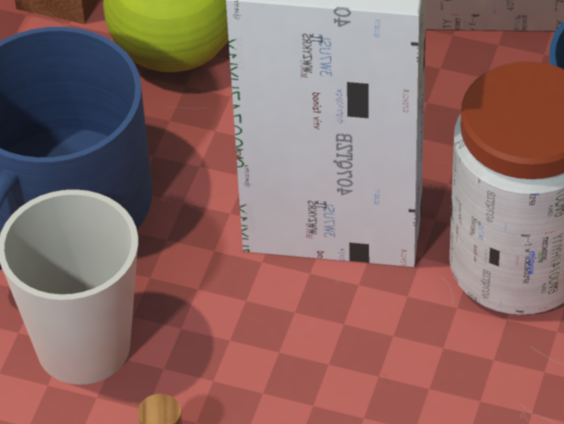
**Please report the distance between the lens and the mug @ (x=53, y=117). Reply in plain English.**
The scene depth at the mug @ (x=53, y=117) is 1.324 m.

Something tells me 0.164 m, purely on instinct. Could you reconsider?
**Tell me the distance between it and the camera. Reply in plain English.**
The depth of the mug @ (x=53, y=117) is 1.324 m.

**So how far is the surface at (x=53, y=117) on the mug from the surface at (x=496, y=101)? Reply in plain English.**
The vector from the surface at (x=53, y=117) on the mug to the surface at (x=496, y=101) has a length of 0.266 m.

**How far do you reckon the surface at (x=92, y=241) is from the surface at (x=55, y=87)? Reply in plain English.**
The vector from the surface at (x=92, y=241) to the surface at (x=55, y=87) has a length of 0.12 m.

